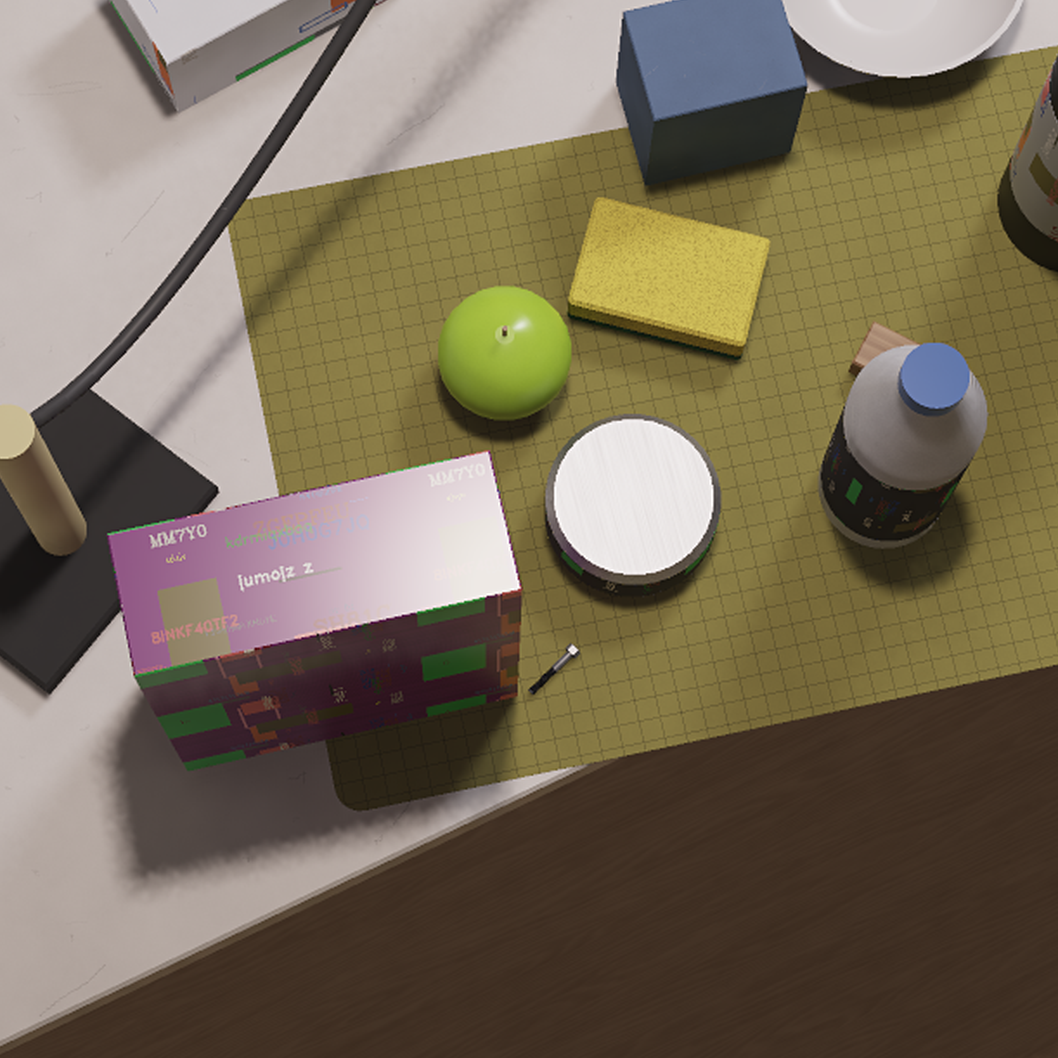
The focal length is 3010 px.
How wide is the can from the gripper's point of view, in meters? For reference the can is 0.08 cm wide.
That 0.08 cm doesn't fit this picture. I'd estimate 0.08 m.
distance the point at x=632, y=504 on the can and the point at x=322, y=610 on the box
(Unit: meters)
0.26 m
